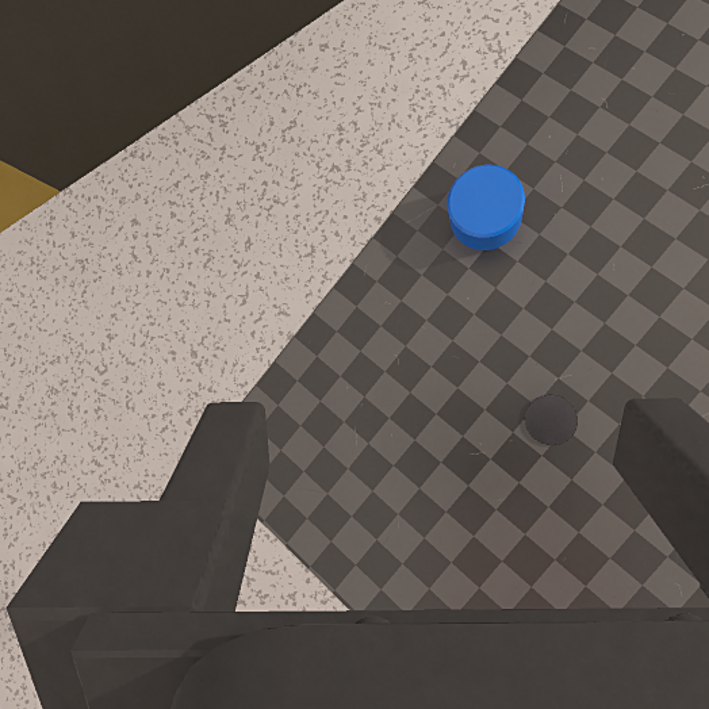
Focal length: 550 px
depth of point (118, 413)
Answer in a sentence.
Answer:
It's about 31.9 centimetres away.
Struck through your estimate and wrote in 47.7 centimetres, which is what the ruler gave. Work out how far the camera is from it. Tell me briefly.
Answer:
Depth: 47.7 centimetres.
